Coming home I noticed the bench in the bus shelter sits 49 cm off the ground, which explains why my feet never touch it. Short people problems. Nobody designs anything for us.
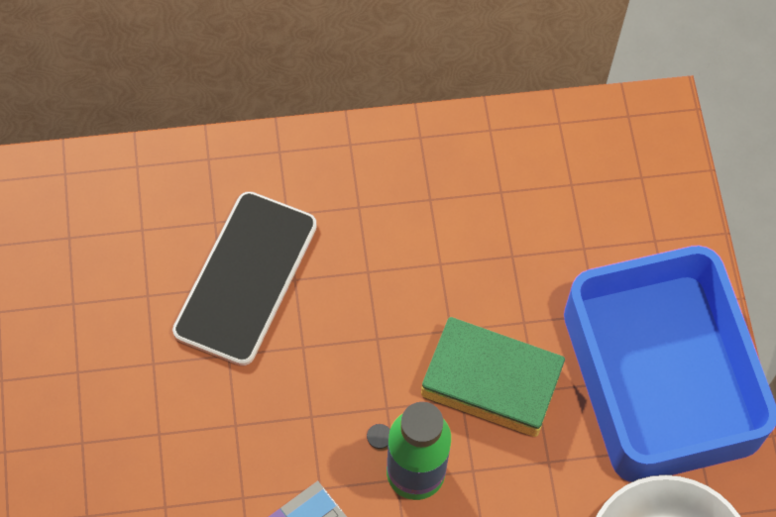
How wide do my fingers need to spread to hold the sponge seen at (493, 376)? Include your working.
Depth ~ 123.7 cm
Edge pixels: (477, 416), (506, 336)
Span in the image = sqrt((506 - 477)**2 + (416 - 336)**2) = 85 px
Focal length ~ 1590 px
Physical span = depth * span in the image / focal length = 123.7 * 85 / 1590 = 6.6 cm
